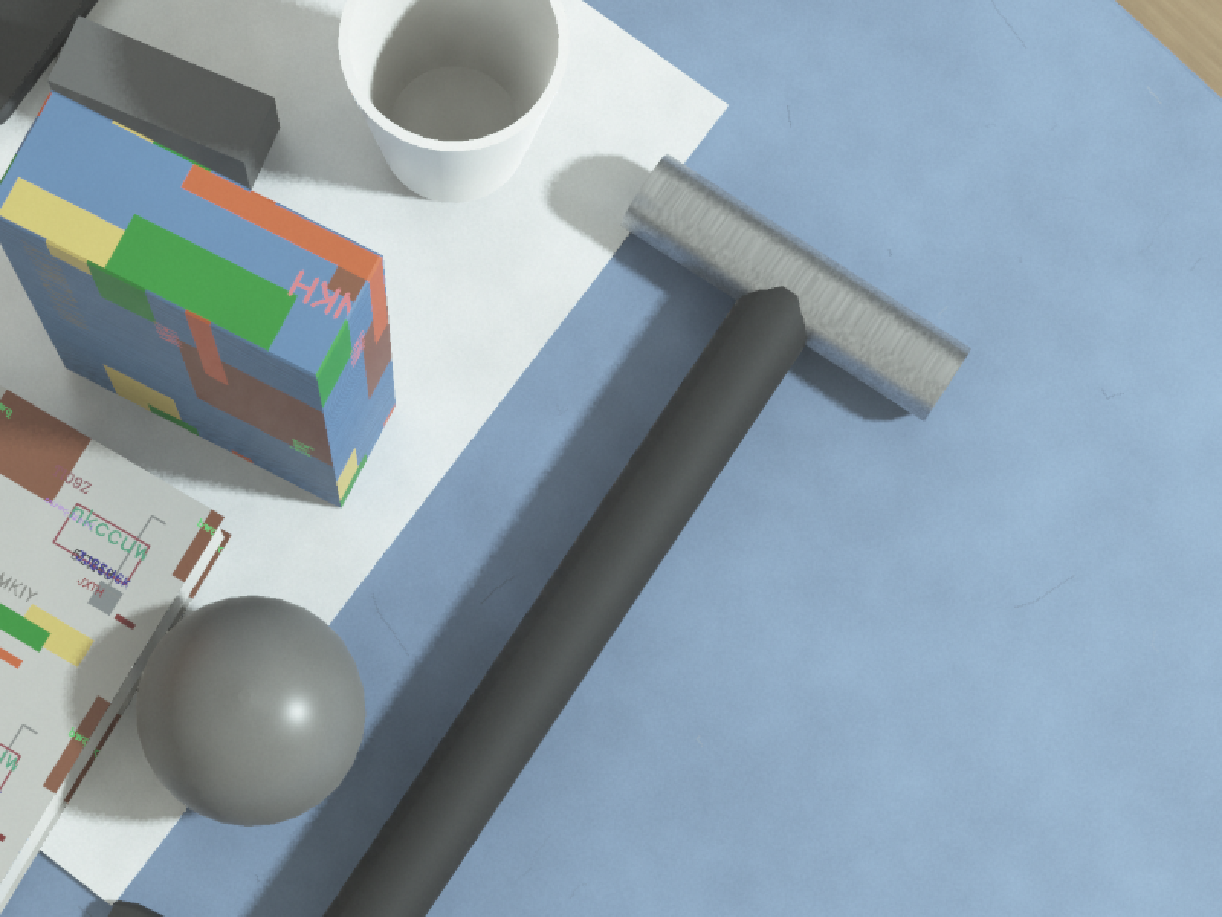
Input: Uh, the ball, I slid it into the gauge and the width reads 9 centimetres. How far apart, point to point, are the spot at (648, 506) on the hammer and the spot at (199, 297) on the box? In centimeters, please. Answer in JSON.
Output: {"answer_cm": 28}
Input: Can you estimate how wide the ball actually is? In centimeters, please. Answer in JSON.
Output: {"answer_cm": 9}
